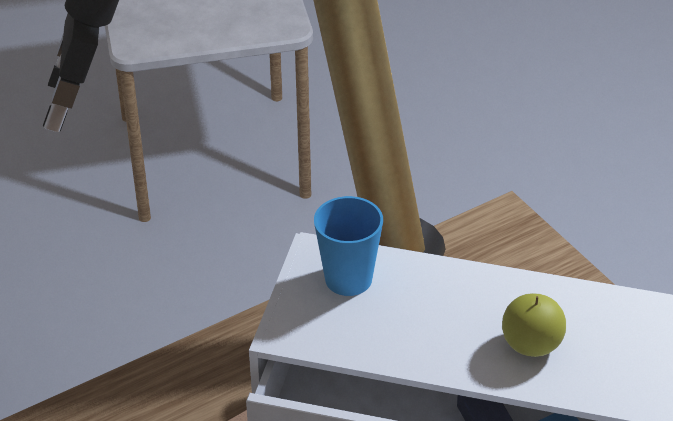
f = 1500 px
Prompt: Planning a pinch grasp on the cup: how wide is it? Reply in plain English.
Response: Looks like 0.06 m.

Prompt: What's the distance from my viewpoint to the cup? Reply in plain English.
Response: That's 1.59 m.

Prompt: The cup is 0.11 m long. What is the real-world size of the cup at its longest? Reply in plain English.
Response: From what you told me, 0.11 m.

